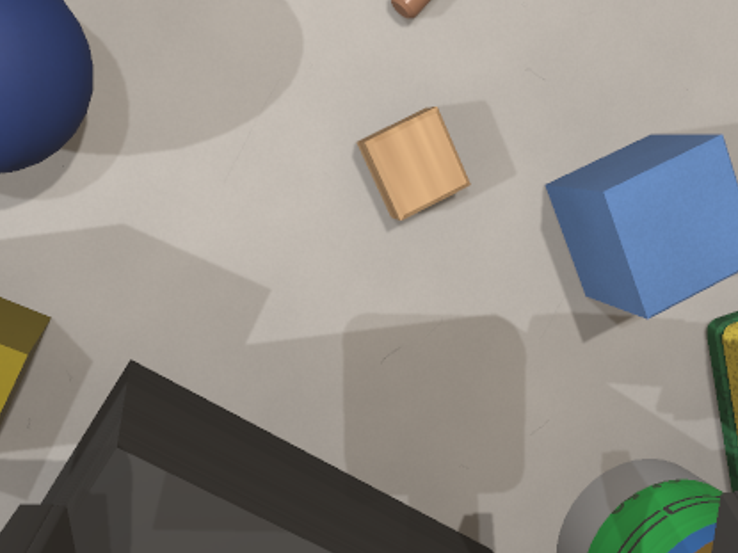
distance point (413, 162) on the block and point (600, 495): ~10.2 cm
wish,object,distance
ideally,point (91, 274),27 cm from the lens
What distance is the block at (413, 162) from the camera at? ~19.1 cm
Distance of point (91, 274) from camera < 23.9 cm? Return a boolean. true
